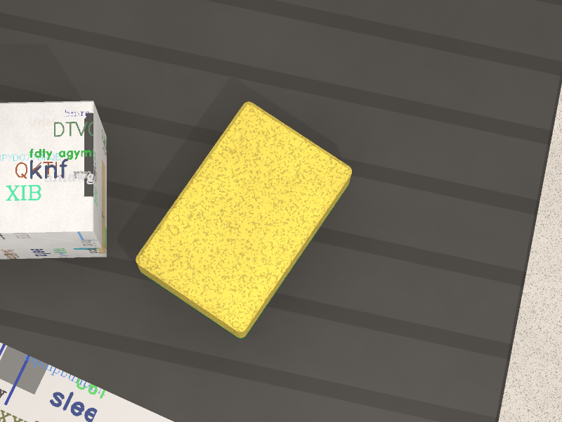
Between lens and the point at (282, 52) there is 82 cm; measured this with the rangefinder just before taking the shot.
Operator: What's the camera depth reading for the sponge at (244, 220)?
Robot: Roughly 76.8 cm.
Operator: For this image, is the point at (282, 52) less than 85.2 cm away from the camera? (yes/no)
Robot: Yes.
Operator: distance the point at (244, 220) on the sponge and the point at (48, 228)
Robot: Roughly 9.8 cm.
